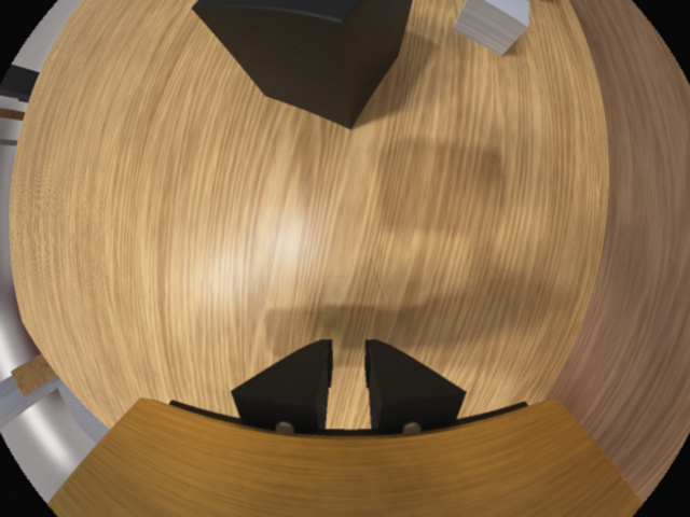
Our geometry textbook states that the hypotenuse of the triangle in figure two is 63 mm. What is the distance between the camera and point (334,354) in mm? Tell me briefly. 123 mm or so.
